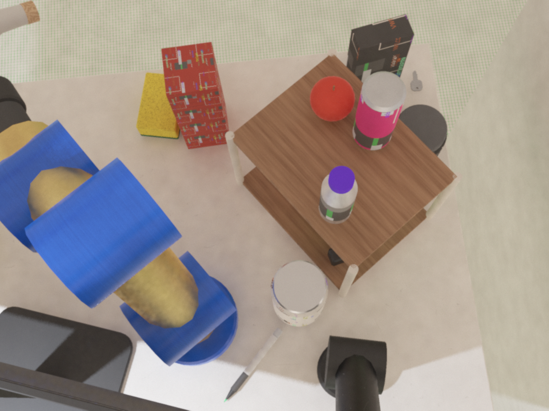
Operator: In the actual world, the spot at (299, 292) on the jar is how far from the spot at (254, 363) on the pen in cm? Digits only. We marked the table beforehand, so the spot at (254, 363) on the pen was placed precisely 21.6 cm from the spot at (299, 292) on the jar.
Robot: 21.6
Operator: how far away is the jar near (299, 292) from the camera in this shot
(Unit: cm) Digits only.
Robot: 118.1
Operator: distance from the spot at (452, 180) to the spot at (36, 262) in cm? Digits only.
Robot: 83.4
